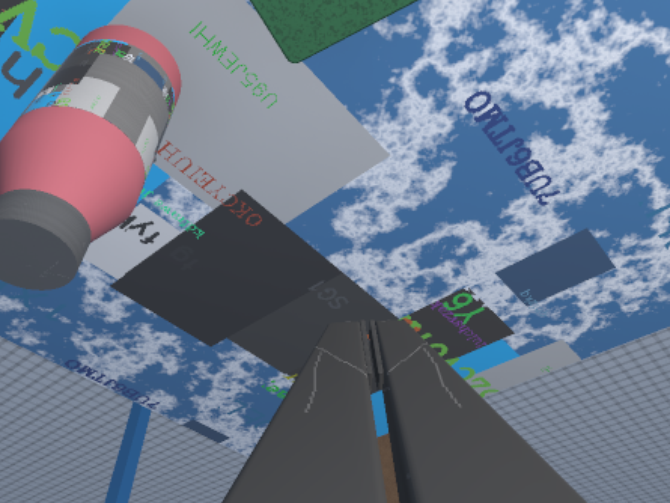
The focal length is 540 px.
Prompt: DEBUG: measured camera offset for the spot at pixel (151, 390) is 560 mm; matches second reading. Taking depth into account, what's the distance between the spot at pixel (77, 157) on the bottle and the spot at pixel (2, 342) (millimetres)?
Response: I get 2842 mm.

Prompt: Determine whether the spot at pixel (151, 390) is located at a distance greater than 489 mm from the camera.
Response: yes

